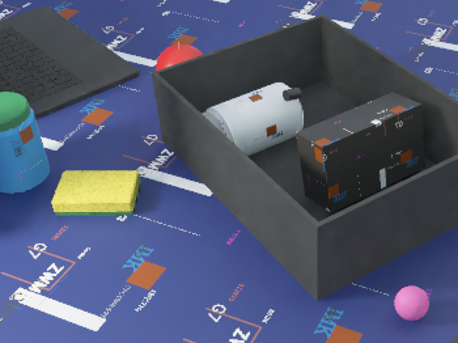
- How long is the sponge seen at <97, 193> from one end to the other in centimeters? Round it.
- 11cm
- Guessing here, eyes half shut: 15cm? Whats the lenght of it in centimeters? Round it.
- 11cm
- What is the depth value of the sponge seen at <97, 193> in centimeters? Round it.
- 103cm
